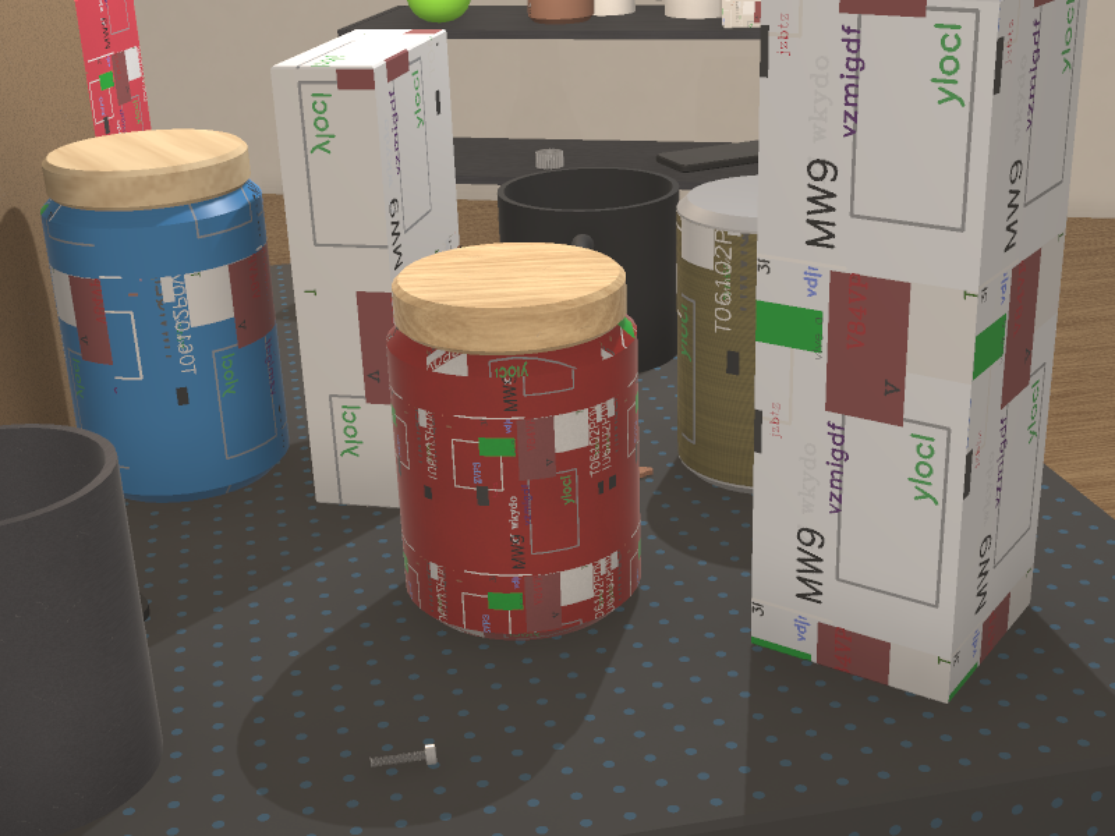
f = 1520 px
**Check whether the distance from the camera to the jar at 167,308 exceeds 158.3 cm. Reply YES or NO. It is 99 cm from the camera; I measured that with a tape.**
NO

